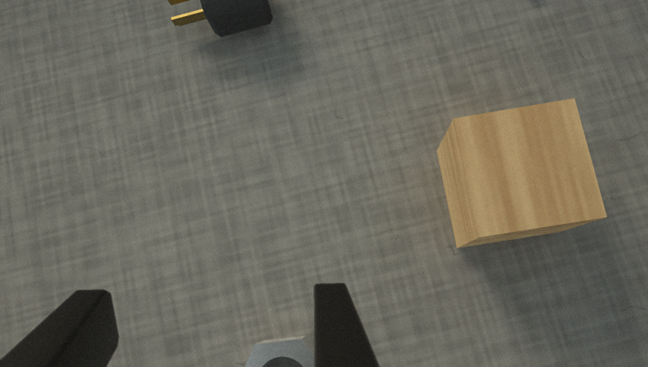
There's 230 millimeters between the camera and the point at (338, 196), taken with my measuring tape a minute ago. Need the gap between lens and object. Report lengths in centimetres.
23
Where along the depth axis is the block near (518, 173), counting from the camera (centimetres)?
18.2
